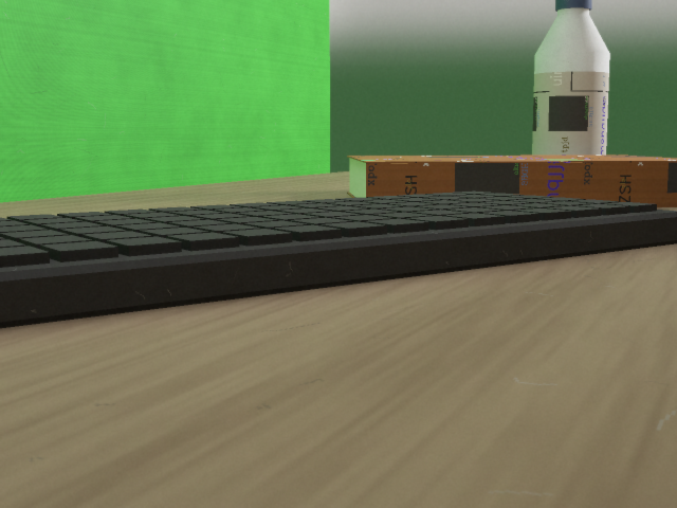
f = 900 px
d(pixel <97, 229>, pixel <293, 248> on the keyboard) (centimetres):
6.8
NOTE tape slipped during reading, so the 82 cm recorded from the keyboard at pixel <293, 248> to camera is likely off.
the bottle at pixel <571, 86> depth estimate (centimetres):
74.3
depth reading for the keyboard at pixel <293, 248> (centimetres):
27.1
